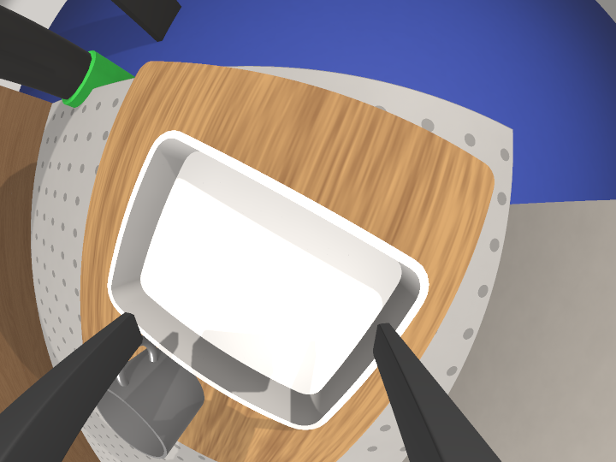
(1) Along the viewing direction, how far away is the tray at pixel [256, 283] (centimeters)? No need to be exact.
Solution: 18 centimetres
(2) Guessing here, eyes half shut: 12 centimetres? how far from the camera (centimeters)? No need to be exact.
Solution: 18 centimetres
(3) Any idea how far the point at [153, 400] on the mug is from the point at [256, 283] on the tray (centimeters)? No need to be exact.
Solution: 14 centimetres
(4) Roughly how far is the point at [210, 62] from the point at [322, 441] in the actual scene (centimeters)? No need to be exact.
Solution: 127 centimetres
